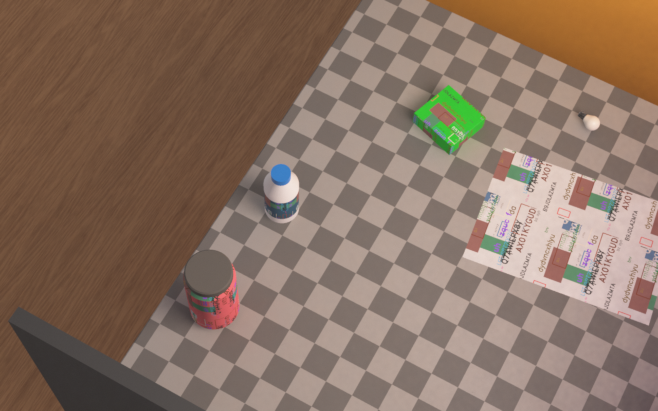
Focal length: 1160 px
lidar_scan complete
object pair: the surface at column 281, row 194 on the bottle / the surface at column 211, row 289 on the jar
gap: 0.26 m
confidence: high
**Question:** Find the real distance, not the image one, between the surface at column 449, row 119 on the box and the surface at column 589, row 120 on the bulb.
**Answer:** approx. 0.29 m

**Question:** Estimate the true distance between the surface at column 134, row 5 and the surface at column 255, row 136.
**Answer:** approx. 0.66 m

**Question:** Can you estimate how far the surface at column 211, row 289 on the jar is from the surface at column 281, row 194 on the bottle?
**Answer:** 0.26 m

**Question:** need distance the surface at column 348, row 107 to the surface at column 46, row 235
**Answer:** approx. 1.44 m

